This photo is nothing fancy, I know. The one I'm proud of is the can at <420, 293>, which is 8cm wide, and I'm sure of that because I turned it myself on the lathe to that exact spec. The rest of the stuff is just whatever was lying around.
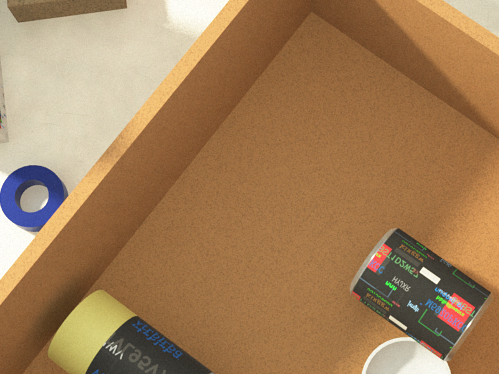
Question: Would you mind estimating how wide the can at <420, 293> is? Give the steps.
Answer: Actual size: about 8.0 cm, as given
Answer: 8.0 cm
